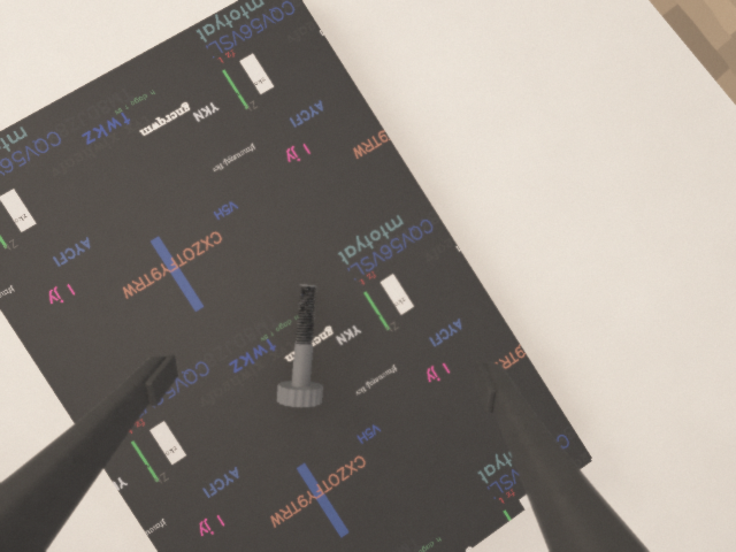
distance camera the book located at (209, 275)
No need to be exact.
14 centimetres

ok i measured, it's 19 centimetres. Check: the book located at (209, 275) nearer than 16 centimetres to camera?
nope

